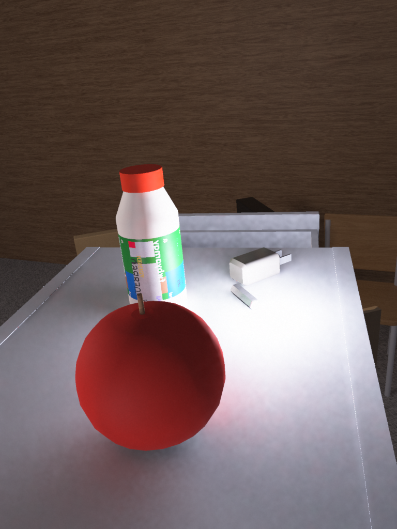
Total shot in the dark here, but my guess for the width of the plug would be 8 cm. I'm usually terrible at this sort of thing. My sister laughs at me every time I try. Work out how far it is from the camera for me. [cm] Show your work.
Real size ≈ 2.6 cm
Edges: (255, 250), (265, 278)
Apparent size = √((265 − 255)² + (278 − 250)²) = 30 px
Focal length ≈ 460 px
Distance from the camera = focal length × real size ÷ apparent size = 460 × 2.6 ÷ 30 = 39.9 cm
